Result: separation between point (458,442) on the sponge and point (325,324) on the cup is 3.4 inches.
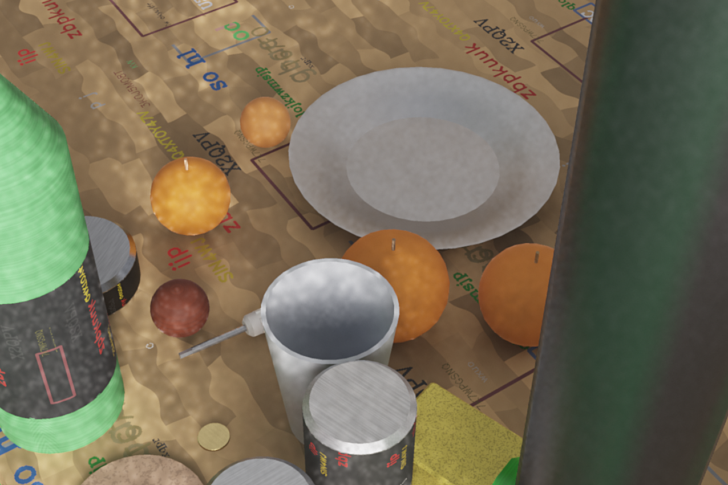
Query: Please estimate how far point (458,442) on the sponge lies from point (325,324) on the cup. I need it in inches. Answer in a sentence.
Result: Point (458,442) on the sponge and point (325,324) on the cup are 3.4 inches apart.
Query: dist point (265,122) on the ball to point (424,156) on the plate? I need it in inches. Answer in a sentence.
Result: The straight-line distance between point (265,122) on the ball and point (424,156) on the plate is 3.9 inches.
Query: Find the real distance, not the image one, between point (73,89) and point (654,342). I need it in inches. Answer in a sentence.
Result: Measured point to point, point (73,89) and point (654,342) are 22.3 inches apart.
